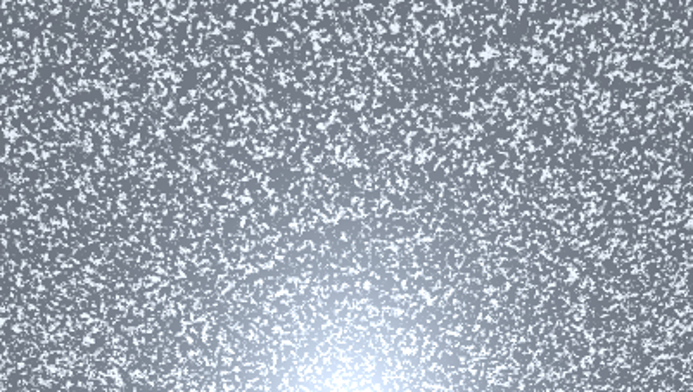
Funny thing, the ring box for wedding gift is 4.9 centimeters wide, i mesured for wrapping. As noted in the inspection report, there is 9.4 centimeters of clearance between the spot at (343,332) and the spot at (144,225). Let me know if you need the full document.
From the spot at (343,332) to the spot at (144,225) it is 9.4 centimeters.
